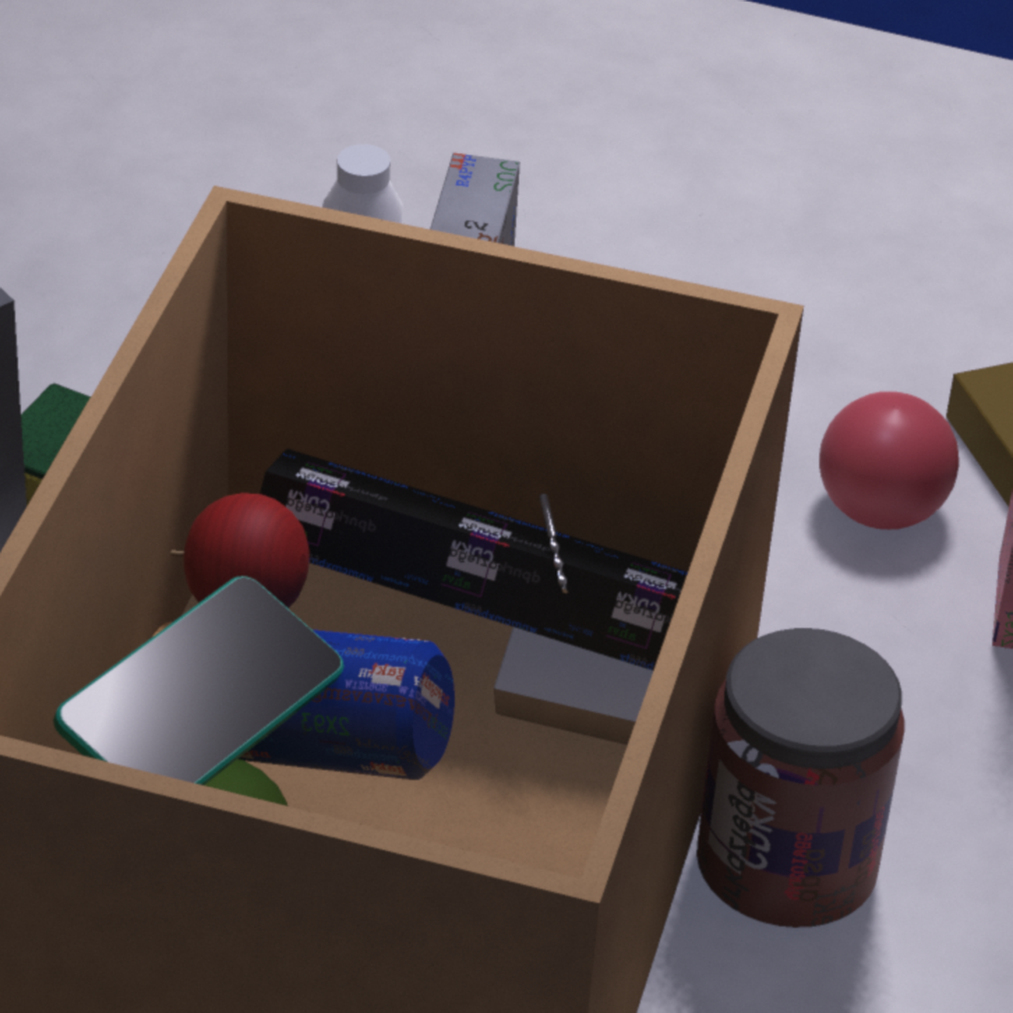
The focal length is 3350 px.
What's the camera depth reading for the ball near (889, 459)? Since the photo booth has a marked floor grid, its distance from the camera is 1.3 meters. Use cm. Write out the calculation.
Distance ≈ 130.0 cm (given)
So the depth is 130.0 cm.
